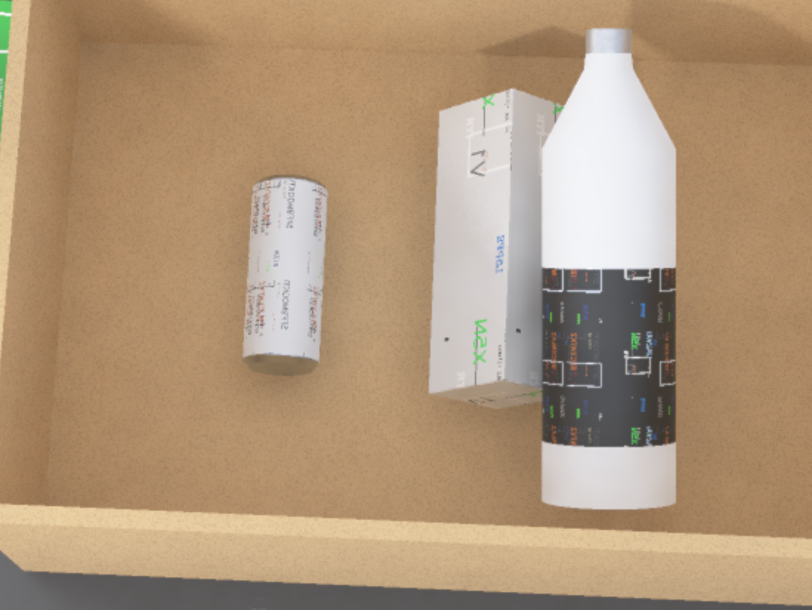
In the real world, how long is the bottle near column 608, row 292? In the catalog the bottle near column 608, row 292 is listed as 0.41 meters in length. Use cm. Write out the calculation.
True size = 41.0 cm (given)
Answer: 41.0 cm
